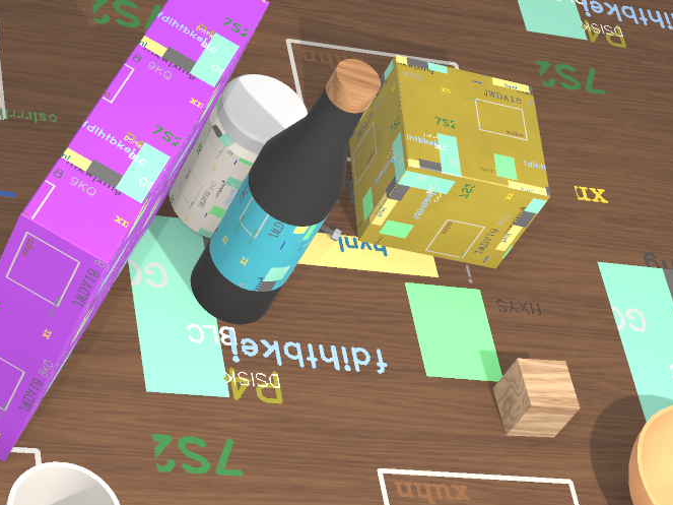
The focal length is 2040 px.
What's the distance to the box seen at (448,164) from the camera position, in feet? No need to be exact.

5 ft.

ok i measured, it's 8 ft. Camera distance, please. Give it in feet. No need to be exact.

8 ft.

